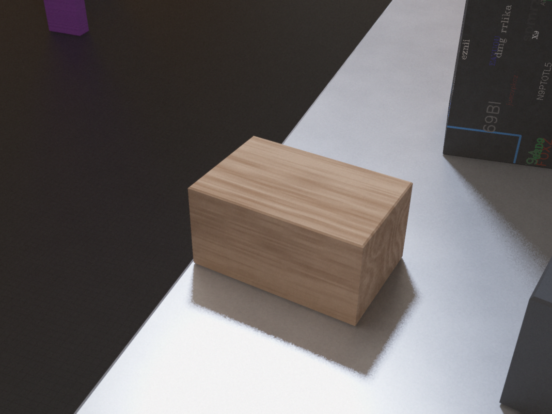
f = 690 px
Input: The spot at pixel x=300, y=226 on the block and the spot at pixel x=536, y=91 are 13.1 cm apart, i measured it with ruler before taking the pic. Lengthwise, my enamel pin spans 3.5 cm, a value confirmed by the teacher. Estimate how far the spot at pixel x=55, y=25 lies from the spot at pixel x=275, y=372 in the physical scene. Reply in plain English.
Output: Measured point to point, the spot at pixel x=275, y=372 and the spot at pixel x=55, y=25 are 254.5 cm apart.
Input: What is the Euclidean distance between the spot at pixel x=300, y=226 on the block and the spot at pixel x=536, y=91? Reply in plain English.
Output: A straight line from the spot at pixel x=300, y=226 on the block to the spot at pixel x=536, y=91 would be 13.1 cm long.
